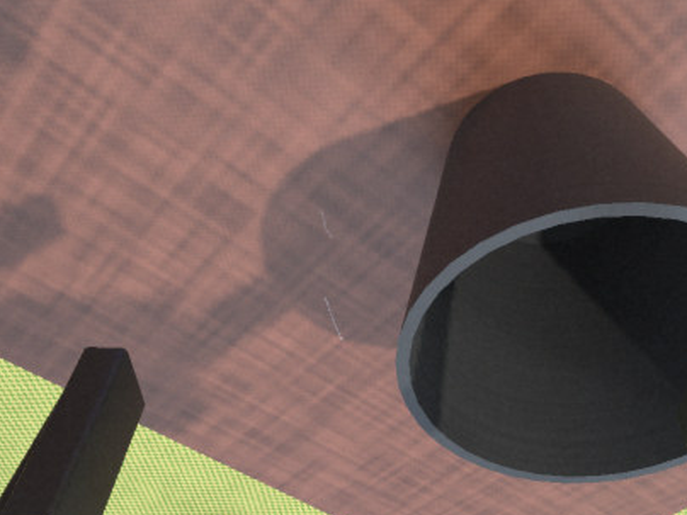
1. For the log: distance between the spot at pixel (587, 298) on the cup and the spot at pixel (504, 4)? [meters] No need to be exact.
0.09
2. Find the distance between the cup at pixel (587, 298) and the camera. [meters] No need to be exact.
0.21
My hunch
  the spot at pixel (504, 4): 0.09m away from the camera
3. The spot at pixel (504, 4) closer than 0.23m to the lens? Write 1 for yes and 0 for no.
1
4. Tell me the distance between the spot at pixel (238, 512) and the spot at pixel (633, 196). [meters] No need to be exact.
1.68
